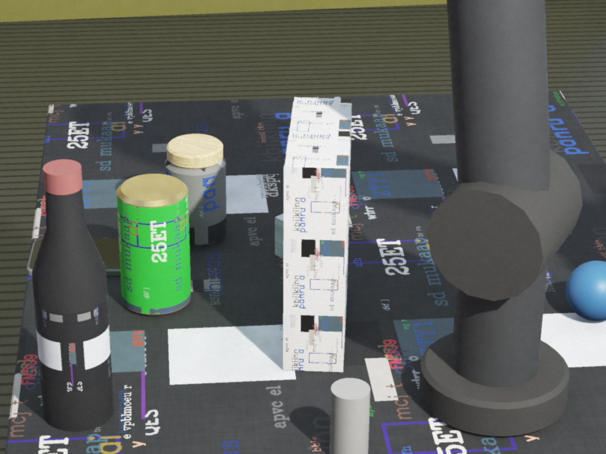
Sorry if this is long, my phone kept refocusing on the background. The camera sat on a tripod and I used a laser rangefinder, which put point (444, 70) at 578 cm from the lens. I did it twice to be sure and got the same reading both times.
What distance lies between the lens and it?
That's 578 cm.
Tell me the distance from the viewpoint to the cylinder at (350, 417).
It's 174 cm away.
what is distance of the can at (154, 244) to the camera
That's 200 cm.
